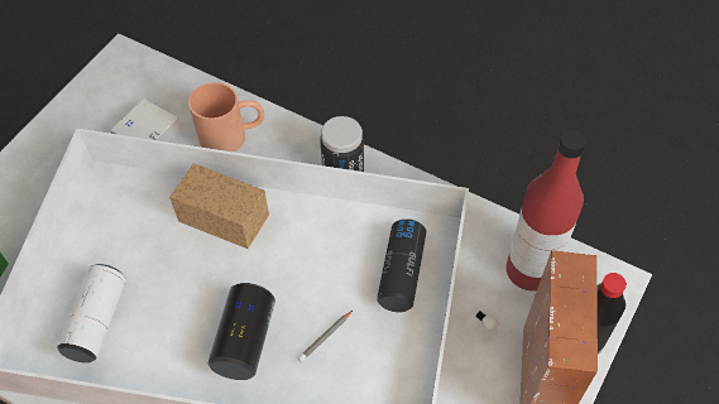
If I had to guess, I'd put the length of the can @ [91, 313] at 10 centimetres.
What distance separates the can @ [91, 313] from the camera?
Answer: 114.1 centimetres
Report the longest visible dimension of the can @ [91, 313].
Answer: 13.9 centimetres
